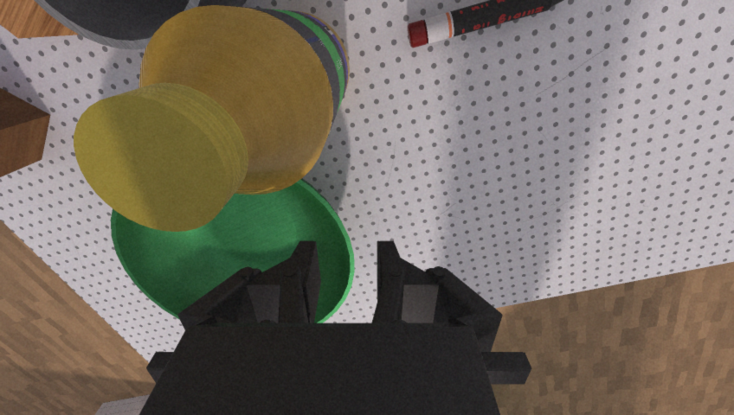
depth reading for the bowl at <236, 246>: 26.2 centimeters
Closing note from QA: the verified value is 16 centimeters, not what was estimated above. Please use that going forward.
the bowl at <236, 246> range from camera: 16 centimeters
